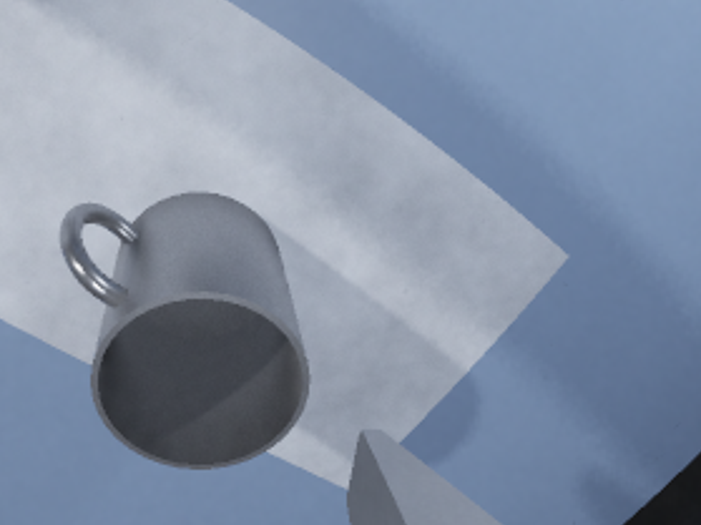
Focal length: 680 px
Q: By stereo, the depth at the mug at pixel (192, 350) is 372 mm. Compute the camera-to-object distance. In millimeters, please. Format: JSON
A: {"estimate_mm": 372}
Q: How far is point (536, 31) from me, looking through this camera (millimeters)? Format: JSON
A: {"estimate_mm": 350}
